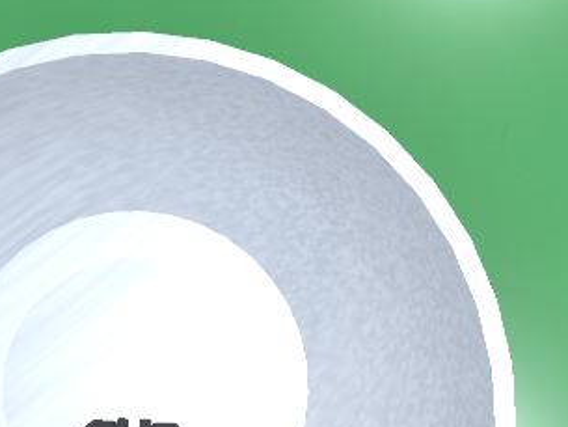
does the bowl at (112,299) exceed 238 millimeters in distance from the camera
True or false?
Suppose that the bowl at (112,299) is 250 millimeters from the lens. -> true
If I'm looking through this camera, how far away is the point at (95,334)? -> 250 millimeters
